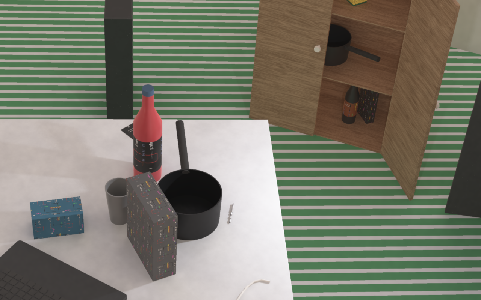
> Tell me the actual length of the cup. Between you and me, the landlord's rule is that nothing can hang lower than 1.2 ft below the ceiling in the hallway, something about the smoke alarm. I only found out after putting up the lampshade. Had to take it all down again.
About 0.4 ft.
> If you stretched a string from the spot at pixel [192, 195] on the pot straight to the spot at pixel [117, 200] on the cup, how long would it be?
About 0.8 ft.
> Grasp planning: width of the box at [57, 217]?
About 0.4 ft.
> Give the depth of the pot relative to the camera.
About 9 ft.
